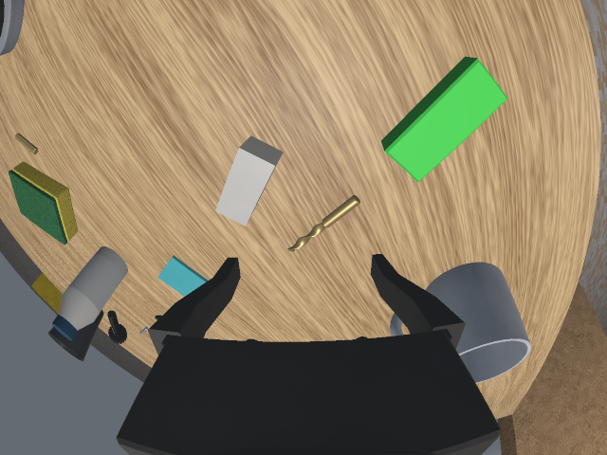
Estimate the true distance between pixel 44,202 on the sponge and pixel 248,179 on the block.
Around 26.1 centimetres

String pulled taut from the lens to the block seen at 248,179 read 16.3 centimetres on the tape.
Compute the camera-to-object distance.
16.3 centimetres

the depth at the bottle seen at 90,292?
Around 22.8 centimetres

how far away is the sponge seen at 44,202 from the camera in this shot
Around 20.5 centimetres

